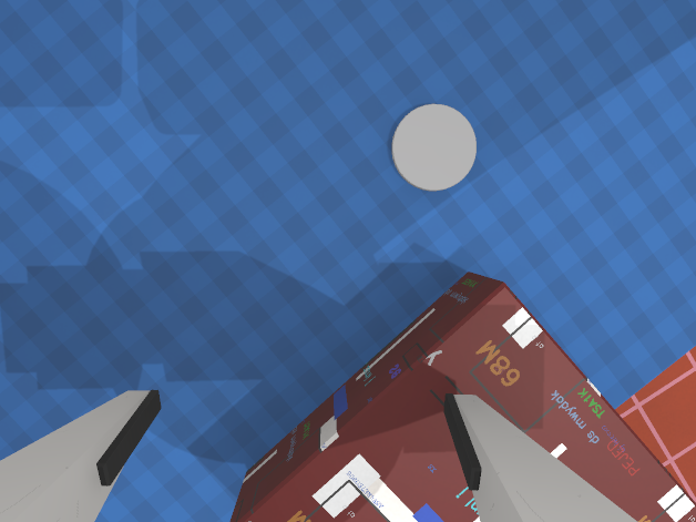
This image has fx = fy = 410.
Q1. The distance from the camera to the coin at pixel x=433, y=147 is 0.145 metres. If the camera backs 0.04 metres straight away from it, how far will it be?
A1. 0.185 metres

